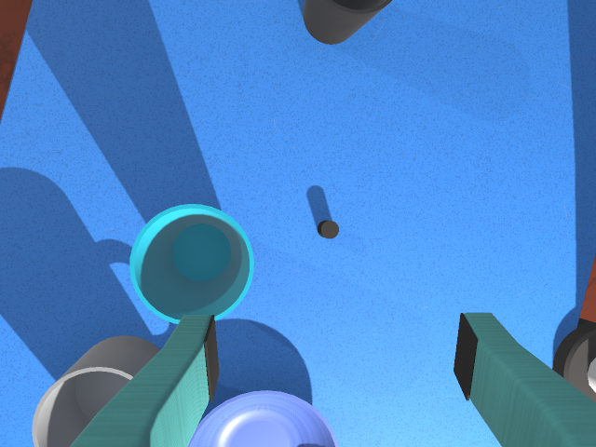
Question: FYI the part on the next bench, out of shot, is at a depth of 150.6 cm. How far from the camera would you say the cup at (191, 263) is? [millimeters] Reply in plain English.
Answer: Estimated at 441 mm.

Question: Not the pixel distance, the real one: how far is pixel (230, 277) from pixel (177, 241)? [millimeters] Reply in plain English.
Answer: I get 68 mm.

